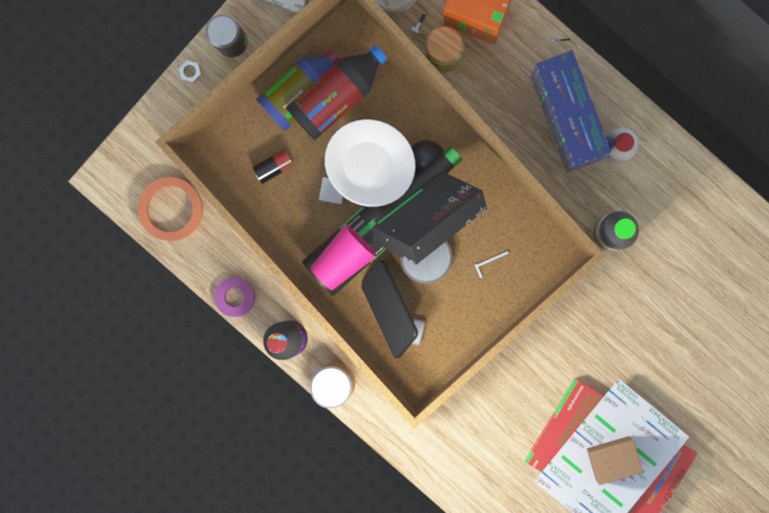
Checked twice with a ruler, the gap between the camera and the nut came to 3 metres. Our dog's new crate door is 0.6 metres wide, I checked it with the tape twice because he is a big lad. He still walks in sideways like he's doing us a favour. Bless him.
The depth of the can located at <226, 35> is 2.9 metres.
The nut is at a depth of 3 metres.
